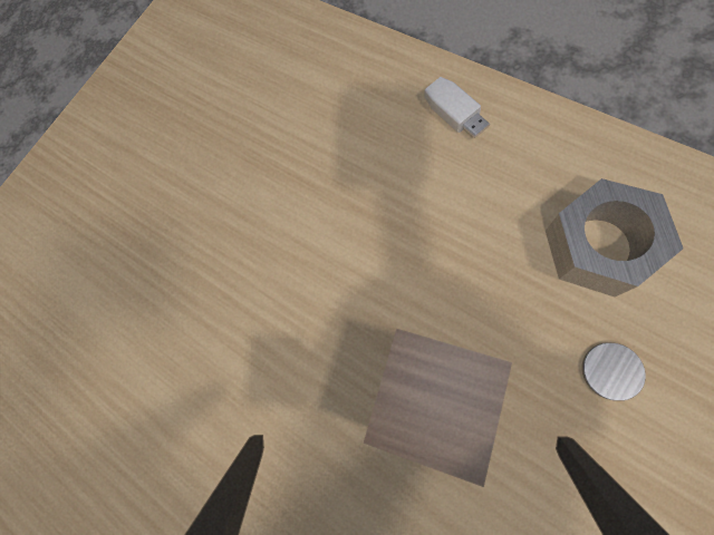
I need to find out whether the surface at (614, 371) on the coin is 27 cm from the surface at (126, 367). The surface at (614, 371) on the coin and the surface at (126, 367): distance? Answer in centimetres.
Roughly 17.7 cm.
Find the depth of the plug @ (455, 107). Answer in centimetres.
Looks like 16.4 cm.
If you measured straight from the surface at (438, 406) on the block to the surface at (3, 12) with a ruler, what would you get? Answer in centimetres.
Approximately 30.8 cm.
